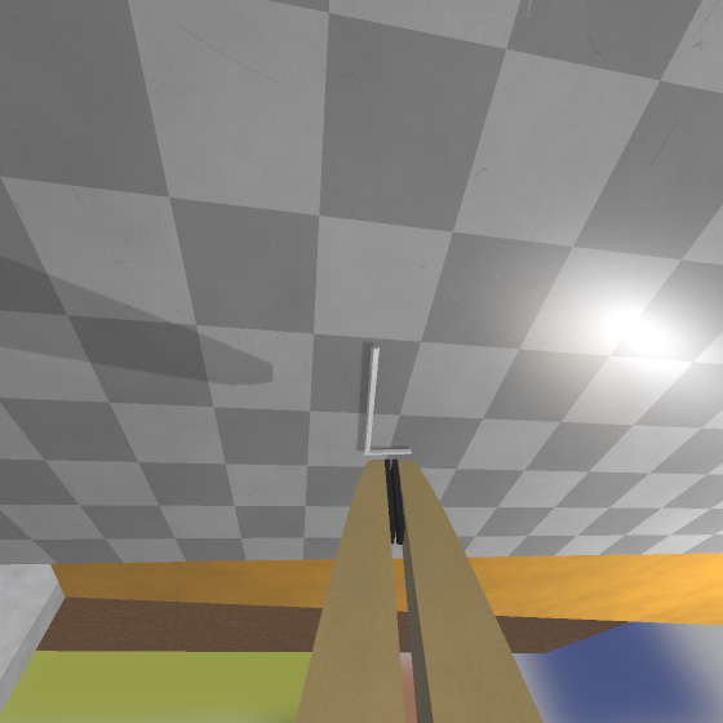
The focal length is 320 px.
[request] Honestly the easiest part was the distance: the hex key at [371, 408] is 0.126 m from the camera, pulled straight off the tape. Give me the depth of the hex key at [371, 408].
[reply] 0.126 m.
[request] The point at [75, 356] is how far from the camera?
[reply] 0.106 m.
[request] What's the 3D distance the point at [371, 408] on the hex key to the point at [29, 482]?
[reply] 0.16 m.
